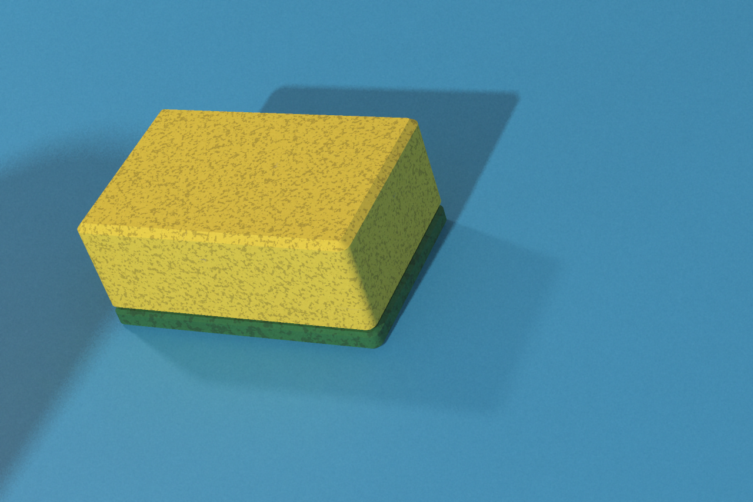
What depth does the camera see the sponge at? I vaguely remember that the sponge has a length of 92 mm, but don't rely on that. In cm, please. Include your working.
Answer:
True size ≈ 9.7 cm
Endpoints: (94, 204), (437, 237)
Apparent size = √((437 − 94)² + (237 − 204)²) = 345 px
Focal length ≈ 1820 px
Depth = focal length × true size ÷ apparent size = 1820 × 9.7 ÷ 345 = 51.2 cm
